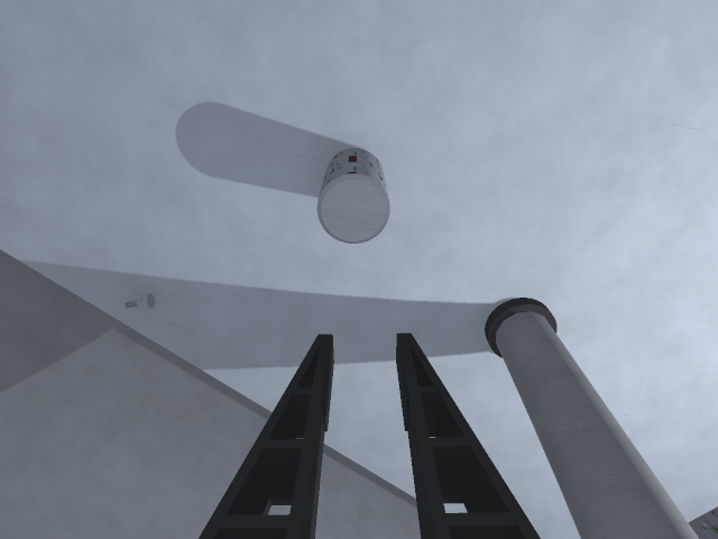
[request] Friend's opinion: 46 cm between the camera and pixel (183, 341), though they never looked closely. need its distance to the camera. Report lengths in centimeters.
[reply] I'd estimate 60.6 cm.
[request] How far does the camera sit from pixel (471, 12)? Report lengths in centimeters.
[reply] 43.2 cm from the camera.
